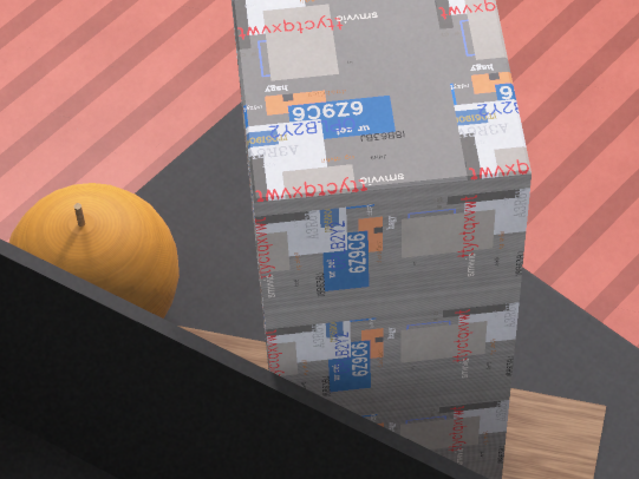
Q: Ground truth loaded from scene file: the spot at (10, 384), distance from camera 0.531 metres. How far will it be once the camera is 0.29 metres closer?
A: 0.241 metres
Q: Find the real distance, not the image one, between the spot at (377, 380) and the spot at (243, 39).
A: 0.09 metres
